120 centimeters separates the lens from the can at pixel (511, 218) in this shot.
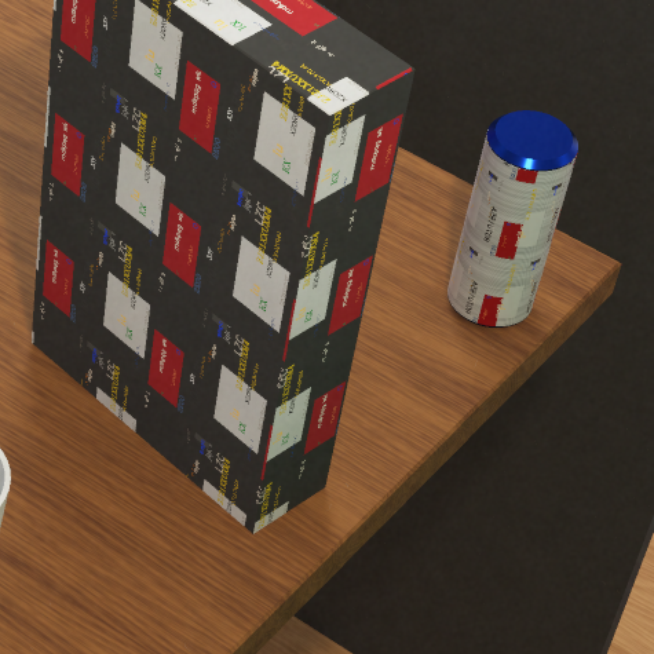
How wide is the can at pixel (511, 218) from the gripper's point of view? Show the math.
Distance = 120.0 cm (as stated)
Opposite edges: (468, 208), (553, 229)
Apparent size = √((553 - 468)² + (229 - 208)²) = 88 px
Focal length ≈ 2280 px
Actual size = distance × apparent size / focal length = 120.0 × 88 / 2280 = 4.6 cm
